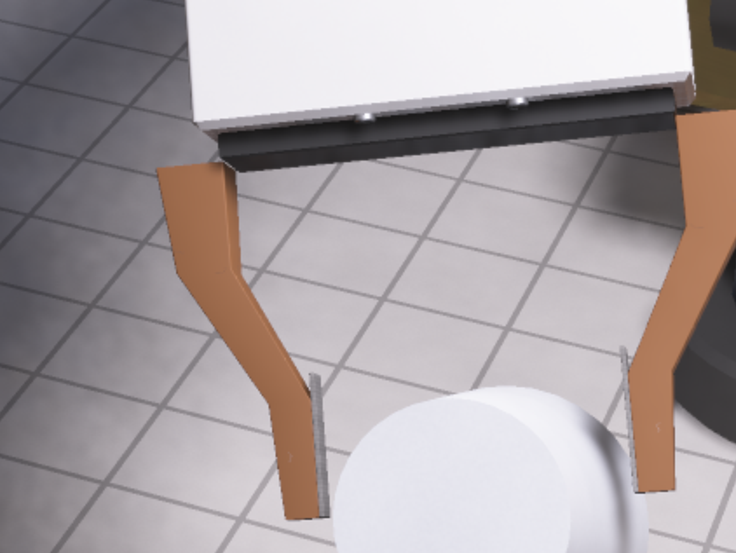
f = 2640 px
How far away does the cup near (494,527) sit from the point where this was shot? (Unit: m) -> roughly 0.528 meters
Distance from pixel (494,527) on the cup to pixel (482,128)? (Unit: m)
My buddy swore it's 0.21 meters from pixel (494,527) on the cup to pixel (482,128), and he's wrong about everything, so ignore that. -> roughly 0.099 meters
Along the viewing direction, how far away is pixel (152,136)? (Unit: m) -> roughly 1.193 meters
